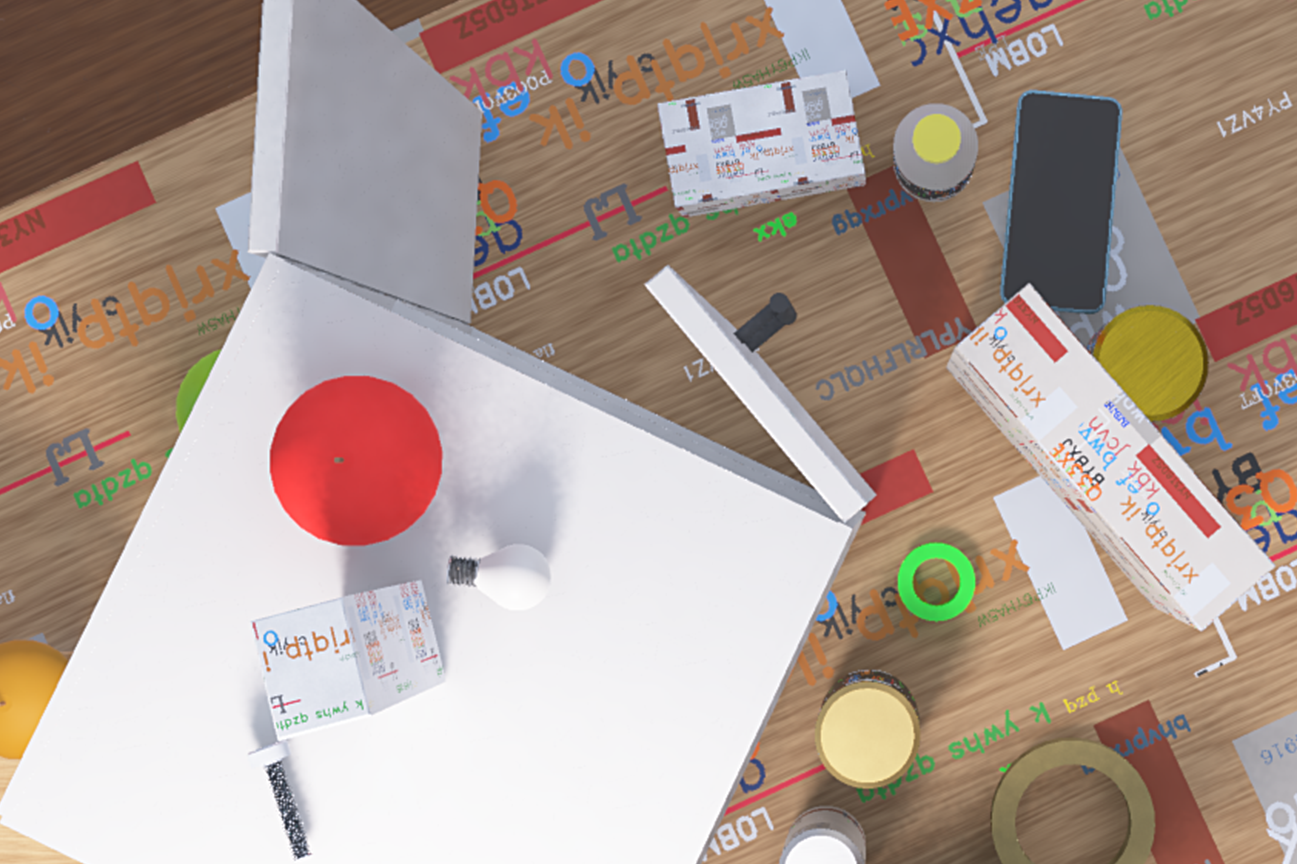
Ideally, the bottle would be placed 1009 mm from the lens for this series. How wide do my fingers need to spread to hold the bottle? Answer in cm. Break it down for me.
Distance ≈ 185.1 cm
Edges: (894, 152), (977, 152)
Size in pixels = 977 - 894 = 83 px
Focal length ≈ 2910 px
Real size = distance · size in pixels / focal length = 185.1 · 83 / 2910 = 5.3 cm
